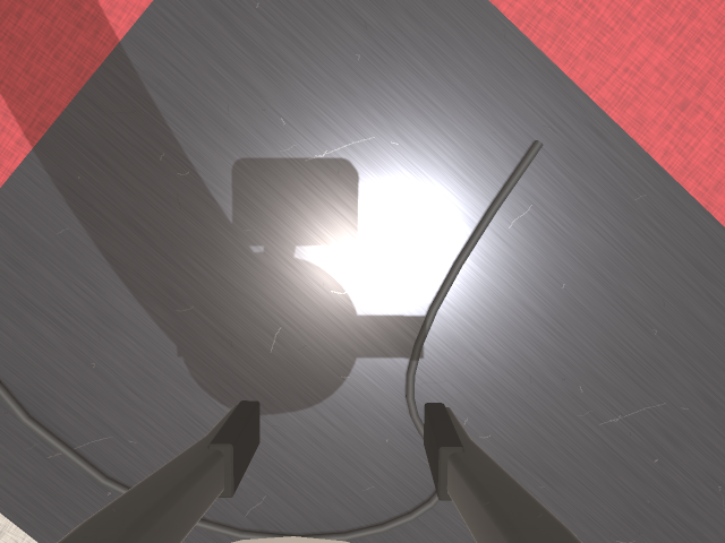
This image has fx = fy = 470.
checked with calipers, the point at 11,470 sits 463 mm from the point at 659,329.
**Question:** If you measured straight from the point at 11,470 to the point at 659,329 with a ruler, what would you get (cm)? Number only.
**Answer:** 46.3

